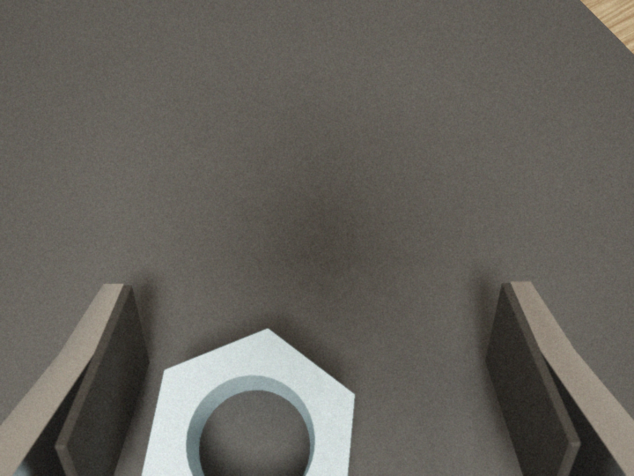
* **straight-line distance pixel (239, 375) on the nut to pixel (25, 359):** 6 centimetres
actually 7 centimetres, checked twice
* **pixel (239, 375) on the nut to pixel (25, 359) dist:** 7 centimetres
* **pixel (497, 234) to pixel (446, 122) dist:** 5 centimetres
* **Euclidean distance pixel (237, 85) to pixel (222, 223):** 6 centimetres
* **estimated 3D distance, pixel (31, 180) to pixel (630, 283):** 20 centimetres
